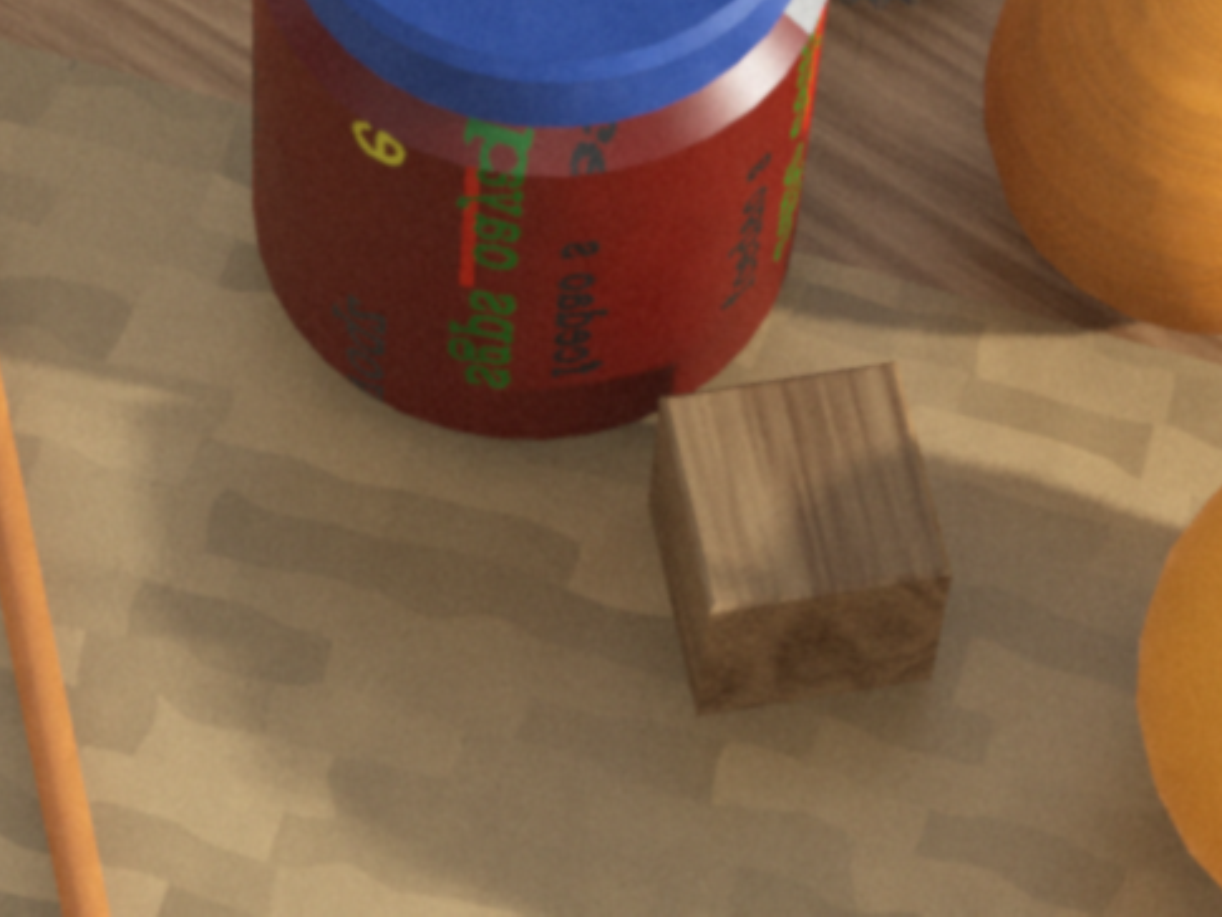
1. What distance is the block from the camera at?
About 84 centimetres
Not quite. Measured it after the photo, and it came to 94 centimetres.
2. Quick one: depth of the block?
94 centimetres
